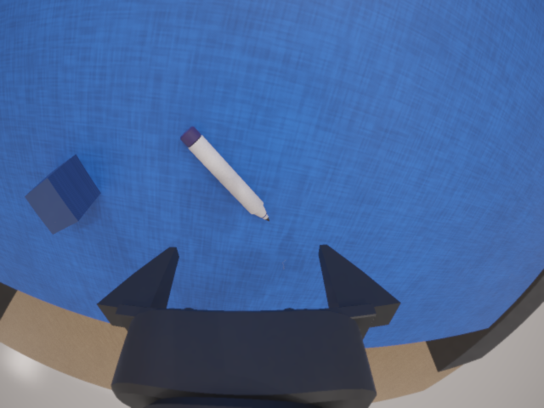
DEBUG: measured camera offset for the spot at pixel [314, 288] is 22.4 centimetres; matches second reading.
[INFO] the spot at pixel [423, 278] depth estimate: 23.3 centimetres
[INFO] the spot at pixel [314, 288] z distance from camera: 22.4 centimetres
